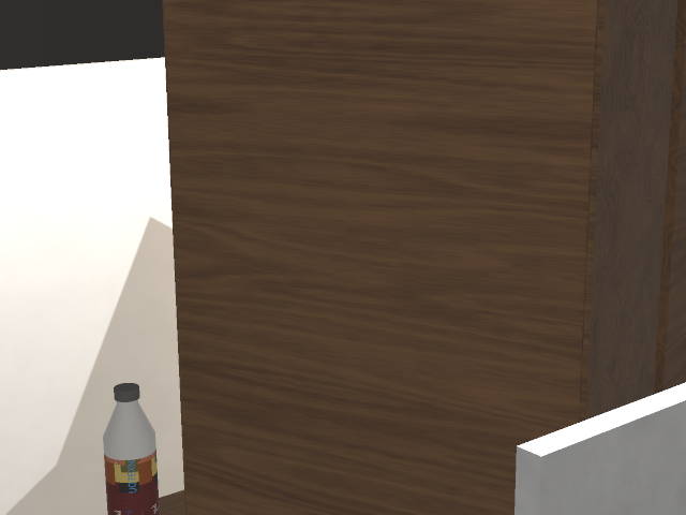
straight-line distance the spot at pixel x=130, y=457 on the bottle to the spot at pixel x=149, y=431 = 1.5 in.
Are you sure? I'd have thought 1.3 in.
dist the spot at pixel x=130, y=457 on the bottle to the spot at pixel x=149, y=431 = 1.5 in.
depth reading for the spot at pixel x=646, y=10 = 41.2 in.
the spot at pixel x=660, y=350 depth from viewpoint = 48.1 in.
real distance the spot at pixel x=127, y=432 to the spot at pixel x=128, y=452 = 0.9 in.
